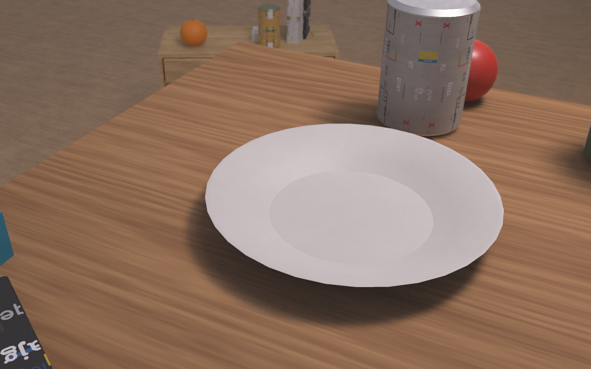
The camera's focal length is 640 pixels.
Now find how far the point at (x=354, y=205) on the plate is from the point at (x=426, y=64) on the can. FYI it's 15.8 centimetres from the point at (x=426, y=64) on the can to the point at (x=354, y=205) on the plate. Straight line: 15.8 centimetres.
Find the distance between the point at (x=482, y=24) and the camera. The depth is 410.6 centimetres.
